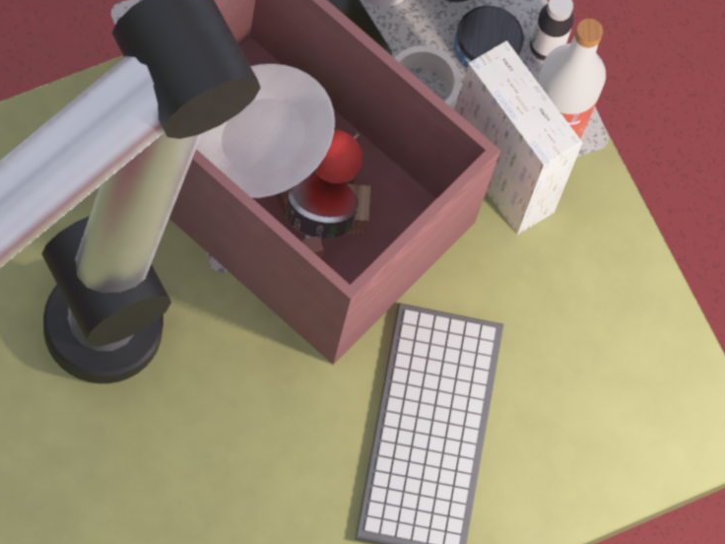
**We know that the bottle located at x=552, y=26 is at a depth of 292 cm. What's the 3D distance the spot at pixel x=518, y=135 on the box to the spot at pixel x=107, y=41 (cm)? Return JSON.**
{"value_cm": 83}

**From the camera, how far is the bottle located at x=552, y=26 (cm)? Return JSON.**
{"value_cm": 292}

